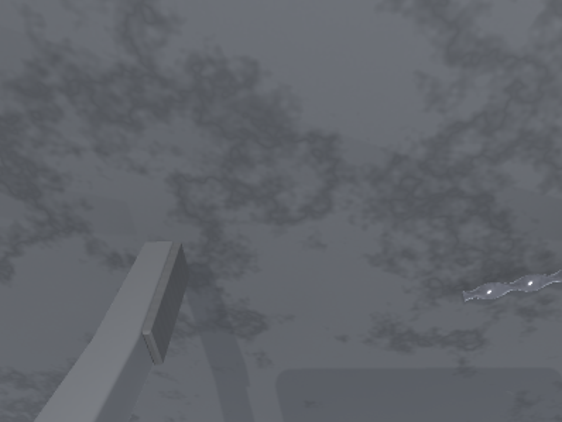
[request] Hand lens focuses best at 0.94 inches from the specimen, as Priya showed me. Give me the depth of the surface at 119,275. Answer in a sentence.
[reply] The camera depth at the surface at 119,275 is 5.1 inches.
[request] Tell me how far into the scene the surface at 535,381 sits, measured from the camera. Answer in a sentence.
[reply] Relative to the camera, the surface at 535,381 sits at a depth of 5.6 inches.
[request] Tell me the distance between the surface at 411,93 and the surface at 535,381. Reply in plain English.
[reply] Straight-line distance, the surface at 411,93 to the surface at 535,381: 4 inches.
